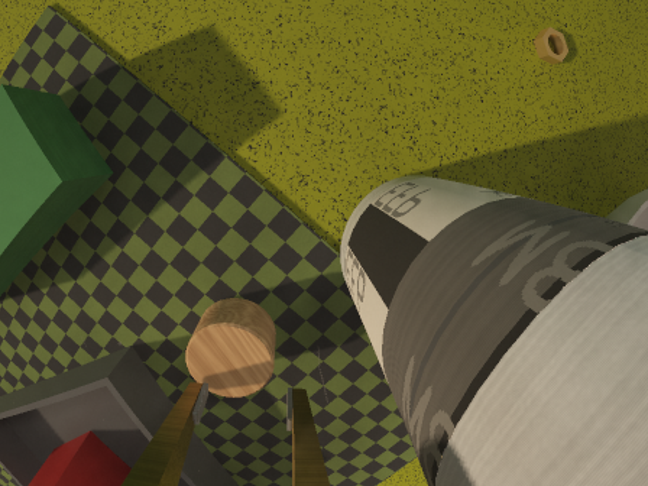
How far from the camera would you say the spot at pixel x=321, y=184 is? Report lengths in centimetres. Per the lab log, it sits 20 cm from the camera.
20

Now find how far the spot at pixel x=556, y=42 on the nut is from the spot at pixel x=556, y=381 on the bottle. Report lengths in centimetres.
23.9

